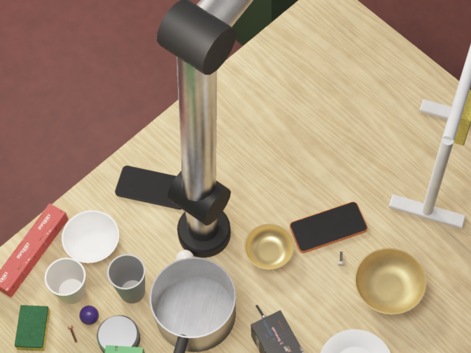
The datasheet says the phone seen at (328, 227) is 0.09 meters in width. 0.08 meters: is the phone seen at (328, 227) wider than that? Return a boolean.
true
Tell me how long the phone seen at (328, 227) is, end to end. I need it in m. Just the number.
0.19
